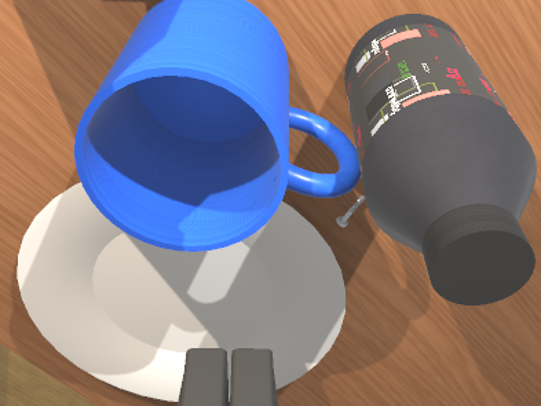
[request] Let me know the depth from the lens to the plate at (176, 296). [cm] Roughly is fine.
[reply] Approx. 38 centimeters.
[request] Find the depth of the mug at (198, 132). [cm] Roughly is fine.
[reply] Approx. 31 centimeters.
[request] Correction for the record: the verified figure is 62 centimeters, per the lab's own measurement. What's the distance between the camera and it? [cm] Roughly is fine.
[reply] 62 centimeters.
